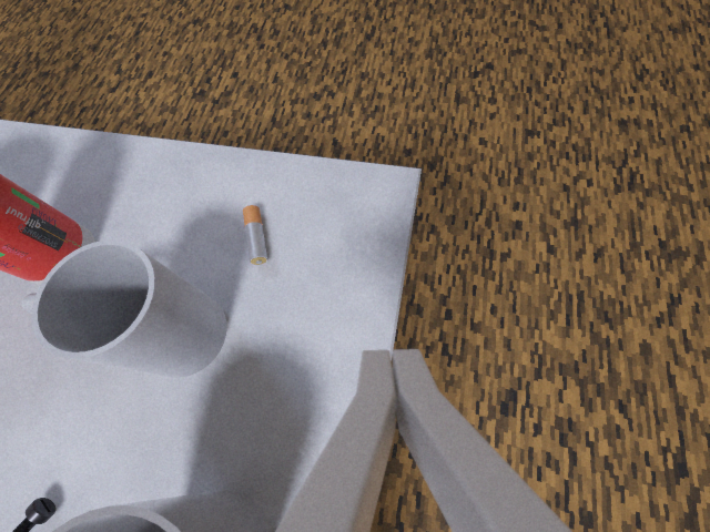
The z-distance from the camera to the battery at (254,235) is 291 millimetres.
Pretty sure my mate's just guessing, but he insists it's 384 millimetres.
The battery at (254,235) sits 291 millimetres from the camera.
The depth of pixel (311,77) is 1291 millimetres.
